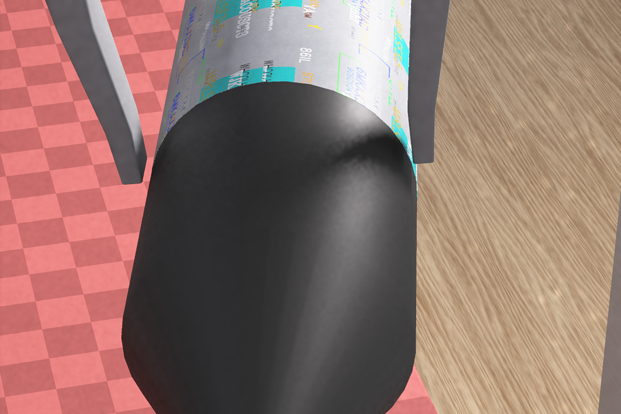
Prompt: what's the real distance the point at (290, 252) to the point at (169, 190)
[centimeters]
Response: 5.9 centimetres.

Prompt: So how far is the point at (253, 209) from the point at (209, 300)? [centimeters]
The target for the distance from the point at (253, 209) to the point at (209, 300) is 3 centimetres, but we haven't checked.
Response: 3.1 centimetres.

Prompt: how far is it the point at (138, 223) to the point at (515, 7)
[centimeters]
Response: 194.8 centimetres.

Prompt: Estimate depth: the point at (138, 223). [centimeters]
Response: 109 centimetres.

